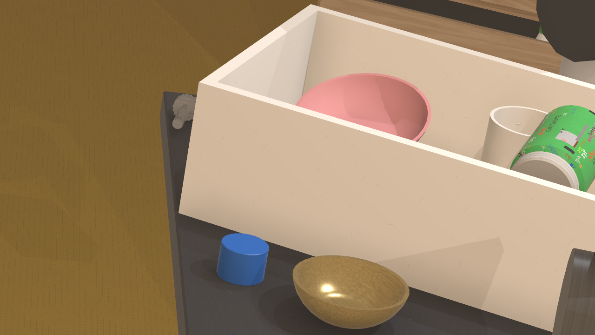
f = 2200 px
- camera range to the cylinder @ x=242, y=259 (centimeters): 175
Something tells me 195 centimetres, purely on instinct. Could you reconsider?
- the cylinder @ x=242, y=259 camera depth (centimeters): 175
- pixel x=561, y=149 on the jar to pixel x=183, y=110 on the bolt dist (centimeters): 41
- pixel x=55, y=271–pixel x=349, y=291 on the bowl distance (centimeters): 164
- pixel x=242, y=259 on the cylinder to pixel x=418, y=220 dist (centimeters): 15
